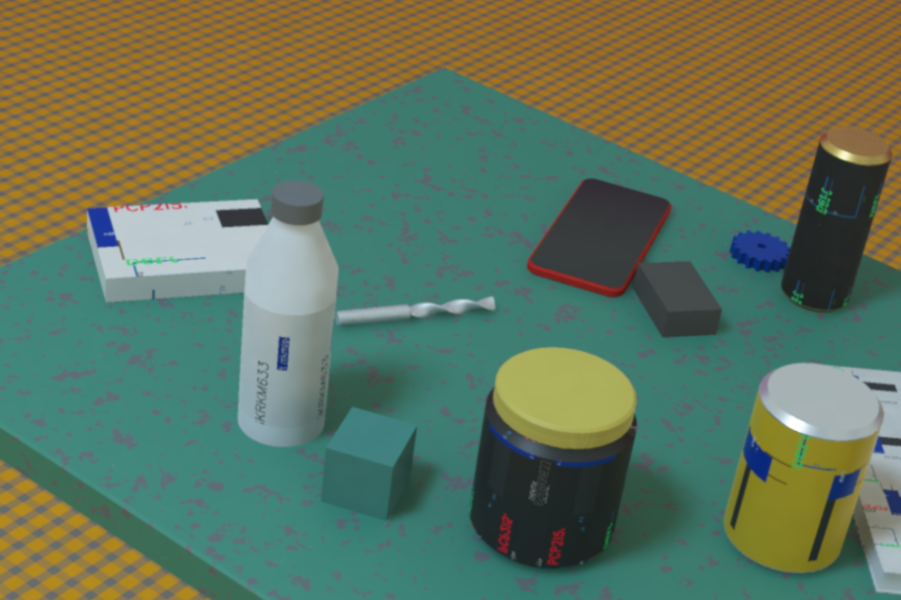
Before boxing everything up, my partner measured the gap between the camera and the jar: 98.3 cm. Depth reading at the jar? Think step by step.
Depth ≈ 98.3 cm, as given
No estimate is needed, so the answer is 98.3 cm.
